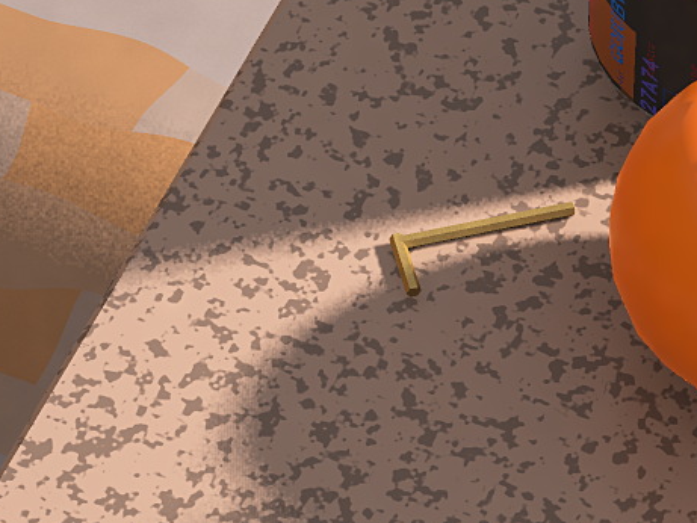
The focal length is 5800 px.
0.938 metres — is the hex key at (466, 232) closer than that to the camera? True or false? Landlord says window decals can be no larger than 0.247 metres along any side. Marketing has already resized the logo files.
false
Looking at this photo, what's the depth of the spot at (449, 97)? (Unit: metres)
1.258 metres
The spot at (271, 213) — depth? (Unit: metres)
1.239 metres
